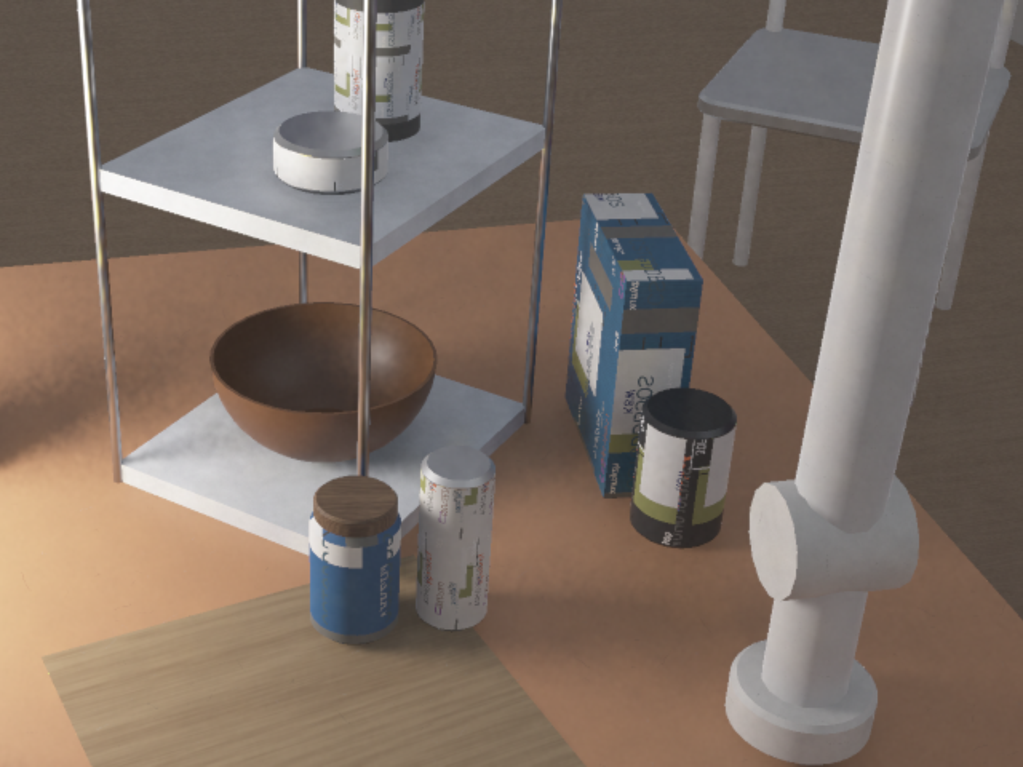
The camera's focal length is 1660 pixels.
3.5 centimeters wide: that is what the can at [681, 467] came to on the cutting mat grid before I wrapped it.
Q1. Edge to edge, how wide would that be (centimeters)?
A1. From what you told me, 3.5 centimeters.

